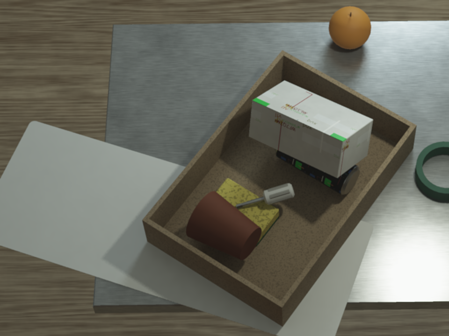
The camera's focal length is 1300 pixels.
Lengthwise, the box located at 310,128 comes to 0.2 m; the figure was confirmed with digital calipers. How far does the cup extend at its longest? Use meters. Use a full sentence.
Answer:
The overall length of the cup works out to 0.1 m.
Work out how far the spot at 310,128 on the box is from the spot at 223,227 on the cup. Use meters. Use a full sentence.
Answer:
Measured in 3D, the distance from the spot at 310,128 on the box to the spot at 223,227 on the cup is 0.2 m.
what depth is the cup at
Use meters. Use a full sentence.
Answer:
The distance between the lens and the cup is 2 m.
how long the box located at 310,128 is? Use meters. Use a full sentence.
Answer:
Along its longest axis, the box located at 310,128 measures 0.2 m.
